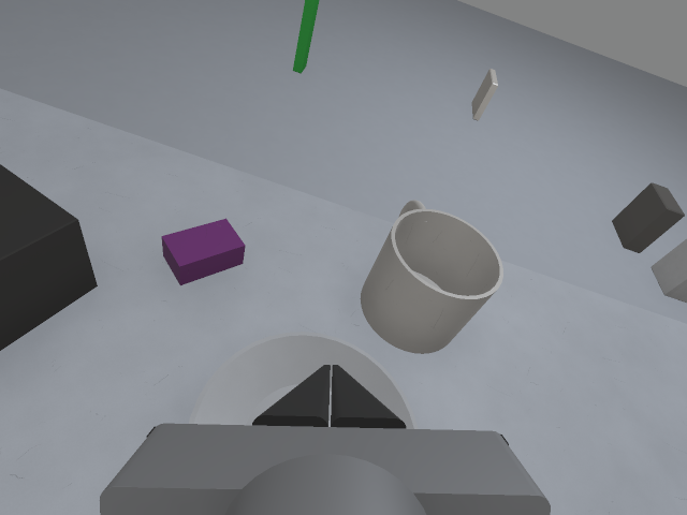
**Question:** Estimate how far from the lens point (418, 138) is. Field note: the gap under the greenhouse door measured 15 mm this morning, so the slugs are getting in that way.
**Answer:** About 1864 mm from the camera.

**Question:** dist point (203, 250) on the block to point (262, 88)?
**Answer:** Estimated: 1669 mm.

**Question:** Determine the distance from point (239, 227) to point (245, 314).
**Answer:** About 95 mm apart.

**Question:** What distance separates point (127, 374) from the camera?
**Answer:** It's roughly 263 mm from the lens.

